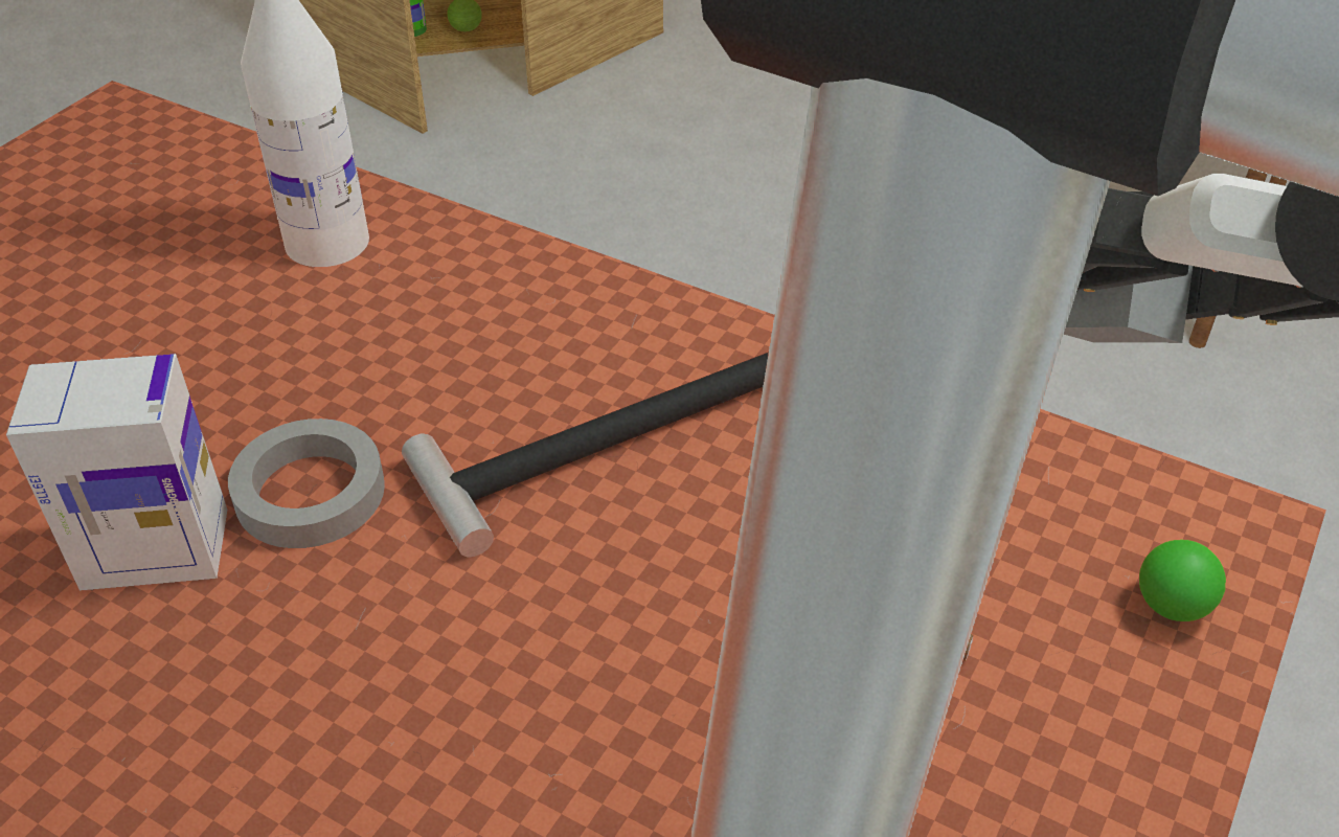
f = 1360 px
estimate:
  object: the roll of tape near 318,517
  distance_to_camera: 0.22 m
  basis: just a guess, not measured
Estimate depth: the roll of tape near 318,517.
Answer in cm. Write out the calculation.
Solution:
True span ~ 10.8 cm
Opposite edges: (233, 502), (381, 465)
Span in pixels = sqrt((381 - 233)**2 + (502 - 465)**2) = 153 px
Distance = focal length * true span / span in pixels = 1360 * 10.8 / 153 = 96.0 cm
